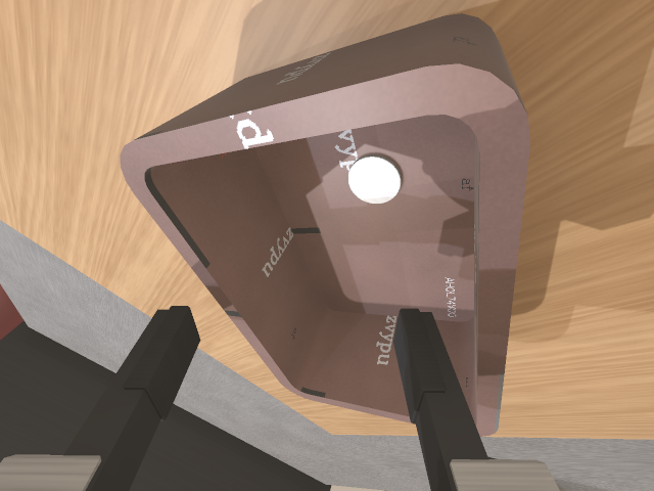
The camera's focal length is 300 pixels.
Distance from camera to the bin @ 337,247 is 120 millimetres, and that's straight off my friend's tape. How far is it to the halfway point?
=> 60 millimetres
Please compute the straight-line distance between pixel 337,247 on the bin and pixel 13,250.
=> 284 millimetres
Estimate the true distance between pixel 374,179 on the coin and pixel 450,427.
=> 66 millimetres
